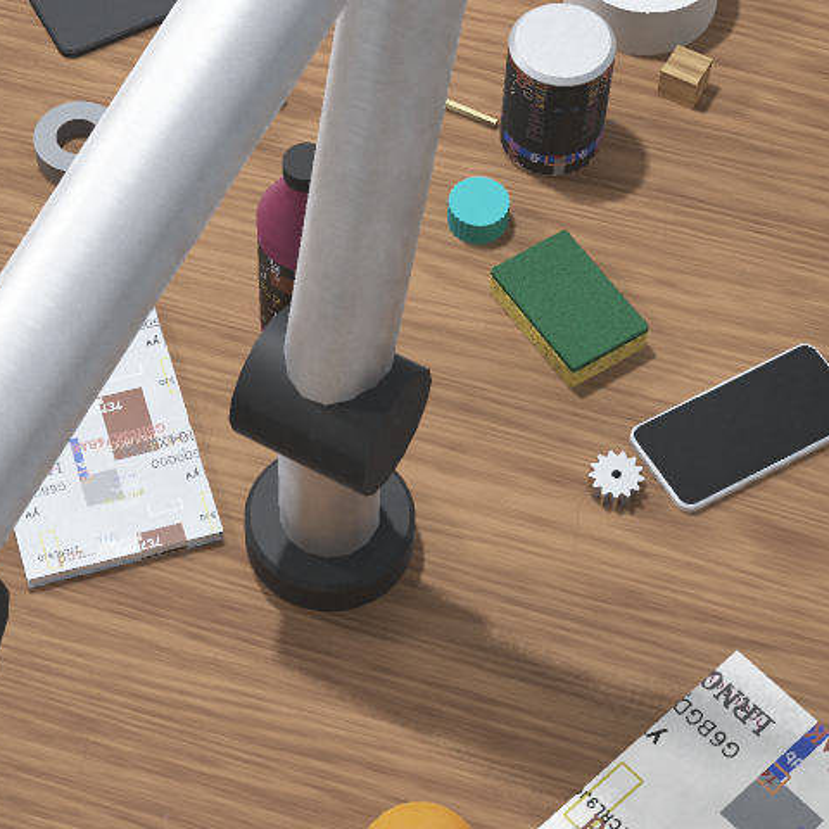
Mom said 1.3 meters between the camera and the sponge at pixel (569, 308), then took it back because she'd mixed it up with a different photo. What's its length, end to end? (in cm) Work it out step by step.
Distance ≈ 171.3 cm
Edge pixels: (522, 252), (614, 363)
Apparent size = √((614 − 522)² + (363 − 252)²) = 144 px
Focal length ≈ 2490 px
Actual size = distance × apparent size / focal length = 171.3 × 144 / 2490 = 9.9 cm
